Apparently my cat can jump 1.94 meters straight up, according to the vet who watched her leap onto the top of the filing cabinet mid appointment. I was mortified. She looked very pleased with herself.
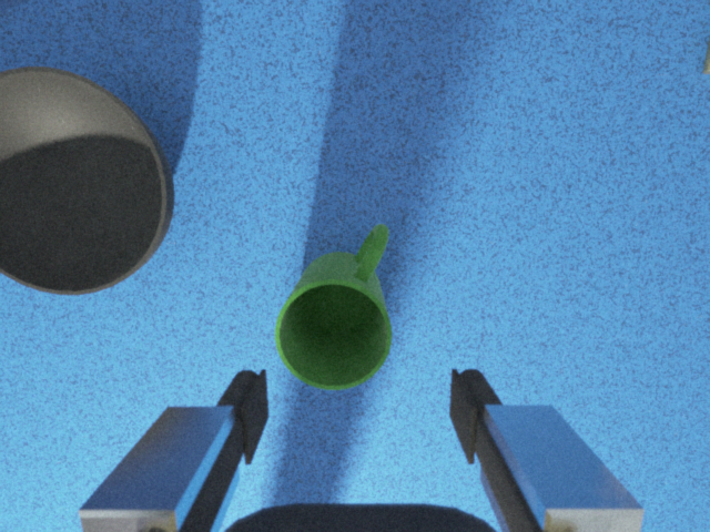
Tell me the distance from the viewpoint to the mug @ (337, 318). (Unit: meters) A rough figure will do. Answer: 0.33 meters
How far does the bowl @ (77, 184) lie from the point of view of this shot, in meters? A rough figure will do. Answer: 0.31 meters
